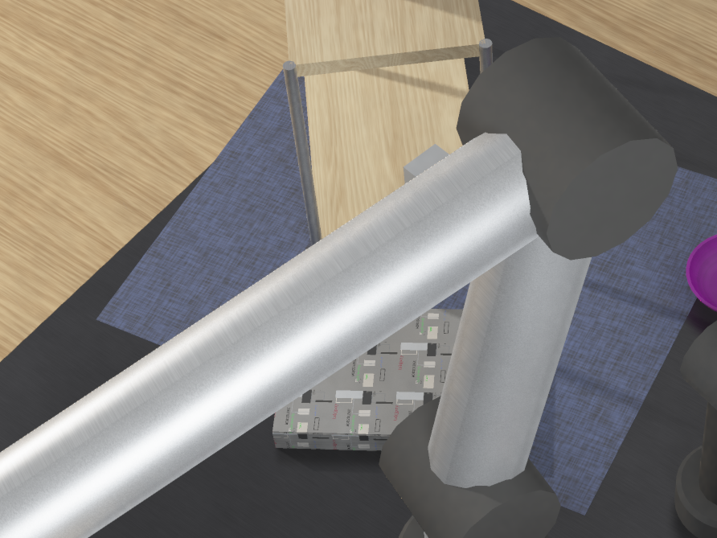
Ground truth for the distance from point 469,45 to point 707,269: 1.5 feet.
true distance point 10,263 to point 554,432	7.1 feet.
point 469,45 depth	6.7 feet.
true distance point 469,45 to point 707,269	1.5 feet.
